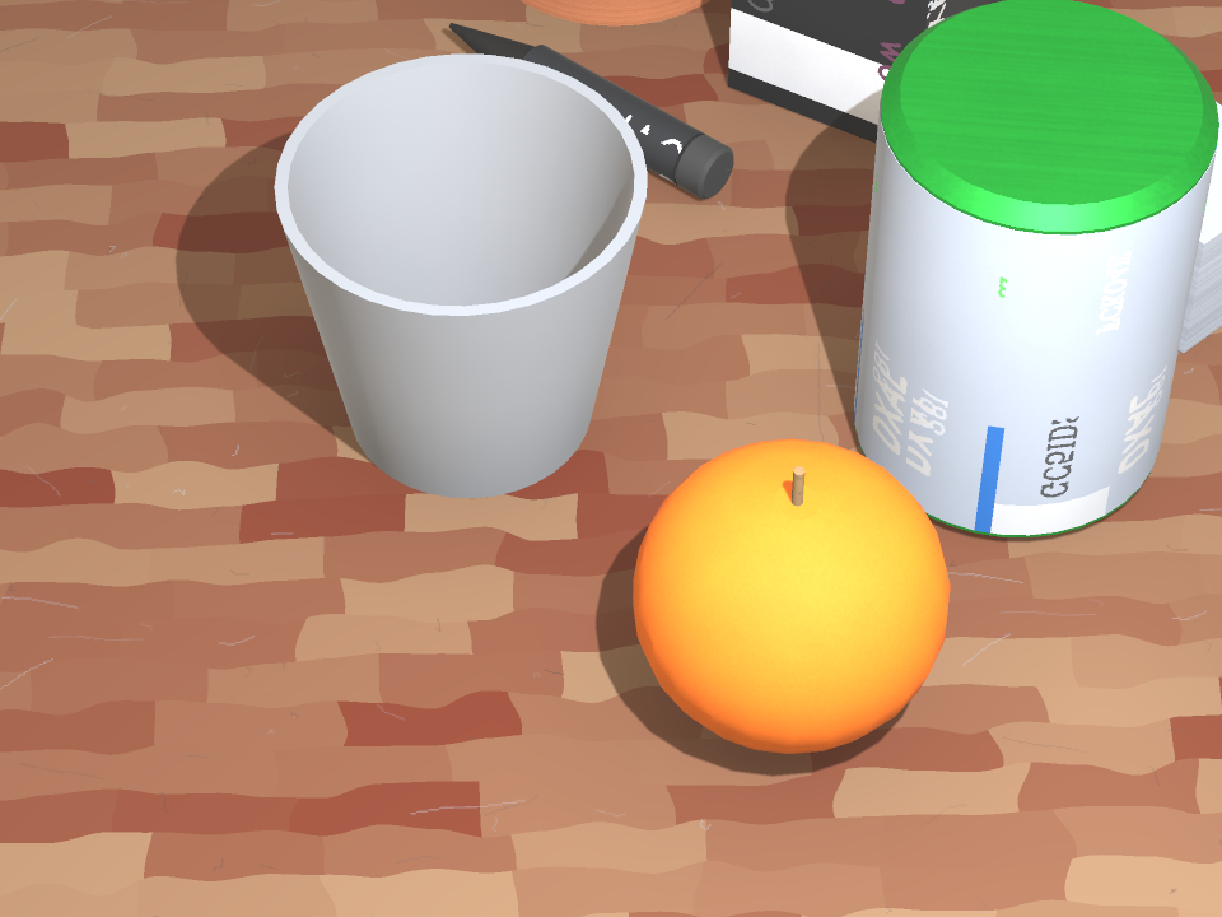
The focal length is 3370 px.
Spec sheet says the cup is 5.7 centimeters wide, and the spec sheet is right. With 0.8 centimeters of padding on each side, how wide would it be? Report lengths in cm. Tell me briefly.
Going by the figure you gave, it's 7.3 centimeters.
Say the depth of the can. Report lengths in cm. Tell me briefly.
The can sits 52.8 centimeters from the camera.
